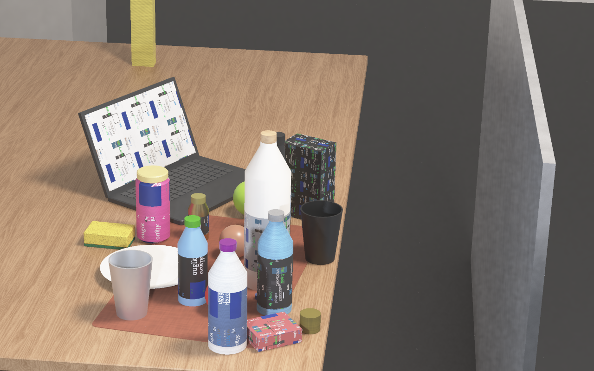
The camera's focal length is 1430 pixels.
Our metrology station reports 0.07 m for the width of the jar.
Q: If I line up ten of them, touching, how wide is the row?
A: 0.7 m
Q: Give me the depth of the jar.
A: approx. 3 m
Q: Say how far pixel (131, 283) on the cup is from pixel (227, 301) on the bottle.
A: approx. 0.22 m
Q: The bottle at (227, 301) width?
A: approx. 0.07 m
